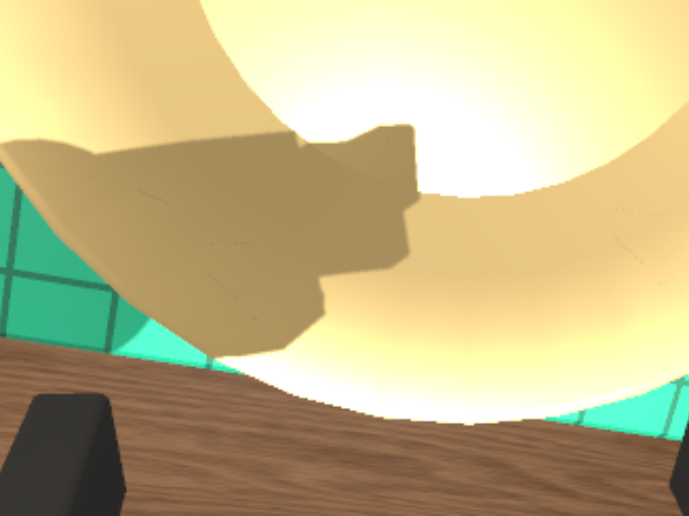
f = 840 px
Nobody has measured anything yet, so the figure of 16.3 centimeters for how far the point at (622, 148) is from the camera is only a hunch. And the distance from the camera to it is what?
I'd say 22.8 centimeters.
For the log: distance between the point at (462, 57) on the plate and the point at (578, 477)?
approx 119.6 centimeters
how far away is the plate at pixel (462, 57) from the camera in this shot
The depth is 21.8 centimeters.
